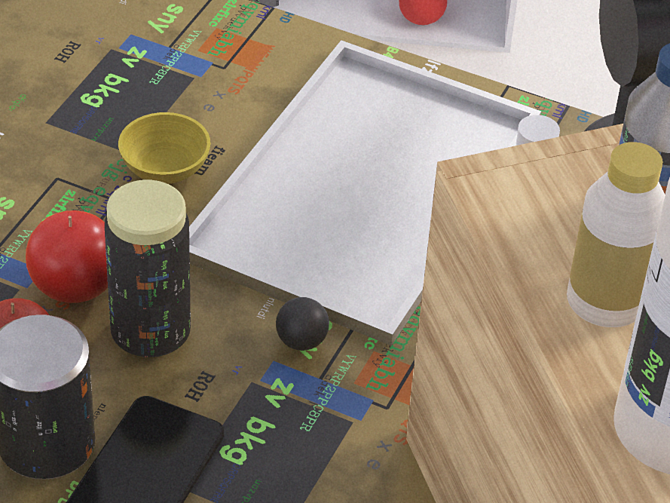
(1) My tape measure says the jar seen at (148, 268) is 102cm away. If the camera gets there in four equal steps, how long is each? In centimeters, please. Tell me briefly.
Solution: That comes to 25.5 centimetres.
